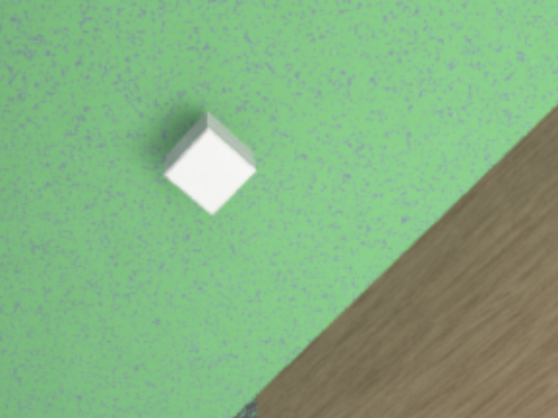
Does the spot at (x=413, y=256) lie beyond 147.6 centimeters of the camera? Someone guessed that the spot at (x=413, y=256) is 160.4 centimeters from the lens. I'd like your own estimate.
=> no
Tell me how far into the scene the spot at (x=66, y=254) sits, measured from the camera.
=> around 40.7 centimeters
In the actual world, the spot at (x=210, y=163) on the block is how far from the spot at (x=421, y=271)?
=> around 75.3 centimeters
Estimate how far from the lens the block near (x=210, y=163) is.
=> around 35.2 centimeters
